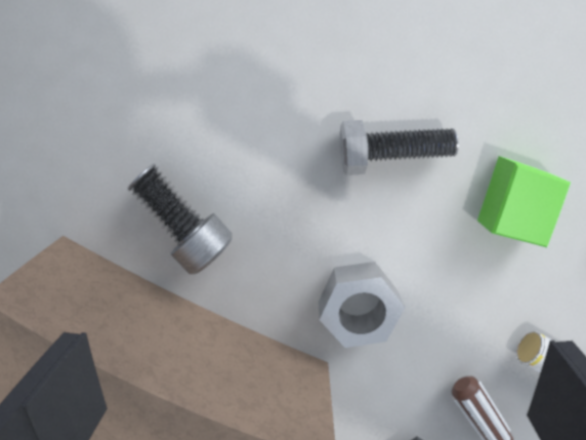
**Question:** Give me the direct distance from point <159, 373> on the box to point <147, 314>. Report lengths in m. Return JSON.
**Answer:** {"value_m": 0.034}

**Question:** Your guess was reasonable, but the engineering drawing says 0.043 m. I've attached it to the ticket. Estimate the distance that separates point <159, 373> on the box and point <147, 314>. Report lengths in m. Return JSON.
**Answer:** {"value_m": 0.043}

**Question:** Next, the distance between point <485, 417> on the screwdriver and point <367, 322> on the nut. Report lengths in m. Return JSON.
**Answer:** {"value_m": 0.113}

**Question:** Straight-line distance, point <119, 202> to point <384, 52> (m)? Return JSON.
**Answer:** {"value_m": 0.164}

